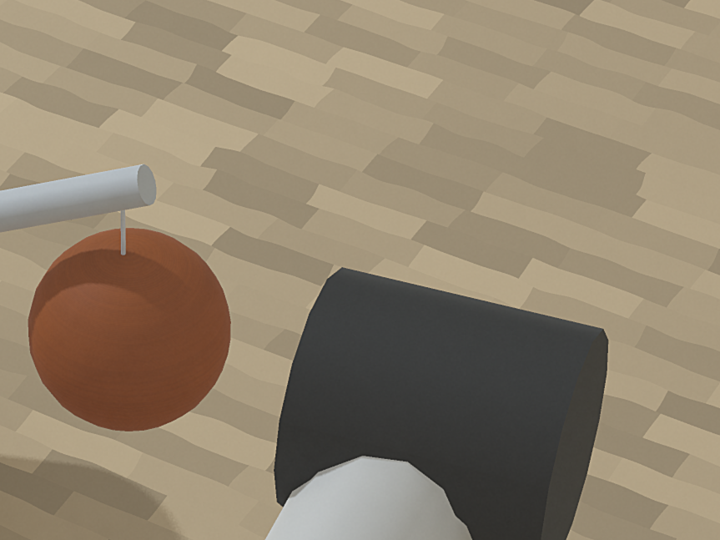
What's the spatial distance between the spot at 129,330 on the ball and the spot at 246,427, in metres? Approximately 0.335 m
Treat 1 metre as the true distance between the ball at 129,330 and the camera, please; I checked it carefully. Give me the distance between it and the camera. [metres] 1 m
